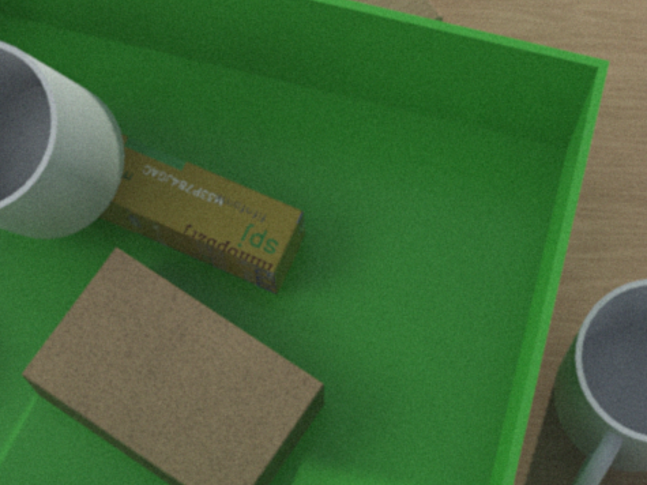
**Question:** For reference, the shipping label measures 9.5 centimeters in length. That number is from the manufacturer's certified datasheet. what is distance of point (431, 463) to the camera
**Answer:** Its depth is about 88 centimeters.

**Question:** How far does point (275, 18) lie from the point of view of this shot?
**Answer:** 87 centimeters or so.

